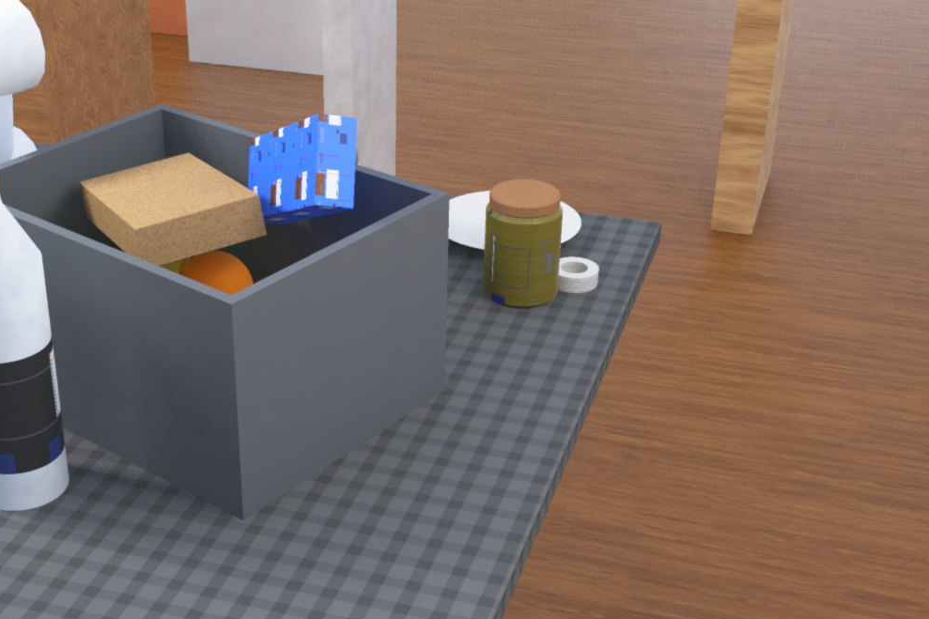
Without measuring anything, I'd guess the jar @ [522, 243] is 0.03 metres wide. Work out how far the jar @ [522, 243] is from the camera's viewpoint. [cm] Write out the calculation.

Actual span ≈ 8.3 cm
Edge pixels: (485, 242), (560, 245)
Apparent span = √((560 − 485)² + (245 − 242)²) = 75 px
Focal length ≈ 1520 px
Distance from the camera = focal length × actual span / apparent span = 1520 × 8.3 / 75 = 168.2 cm
